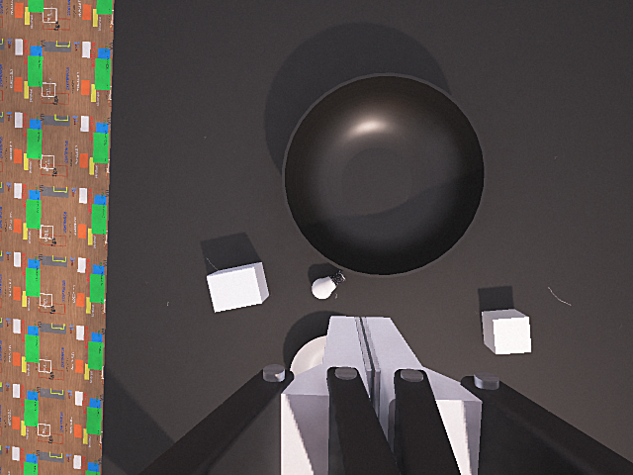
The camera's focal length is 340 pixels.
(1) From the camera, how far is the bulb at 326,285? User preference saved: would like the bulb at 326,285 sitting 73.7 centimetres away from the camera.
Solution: 37.5 centimetres.
